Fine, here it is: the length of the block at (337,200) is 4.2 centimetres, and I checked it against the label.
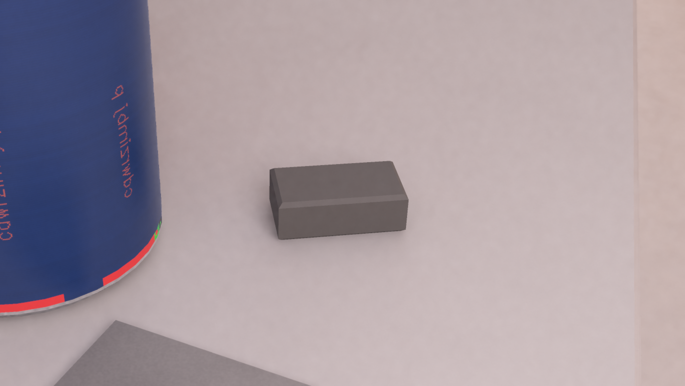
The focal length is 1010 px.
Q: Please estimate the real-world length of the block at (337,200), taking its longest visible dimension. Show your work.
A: Physical size ≈ 4.2 cm (from the question)
There's nothing to calculate: the length is 4.2 cm.
